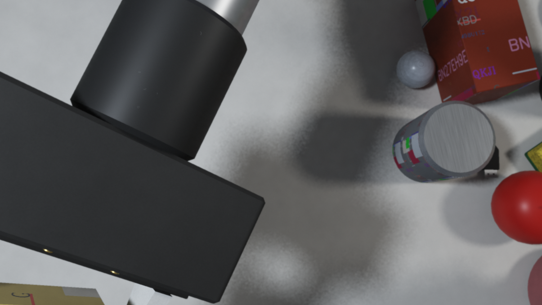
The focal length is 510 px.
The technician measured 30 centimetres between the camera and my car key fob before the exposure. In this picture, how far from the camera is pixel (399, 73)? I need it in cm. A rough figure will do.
58 centimetres
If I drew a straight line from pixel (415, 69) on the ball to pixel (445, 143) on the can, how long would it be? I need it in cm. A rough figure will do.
11 centimetres
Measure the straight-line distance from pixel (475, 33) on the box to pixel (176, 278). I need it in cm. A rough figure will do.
40 centimetres
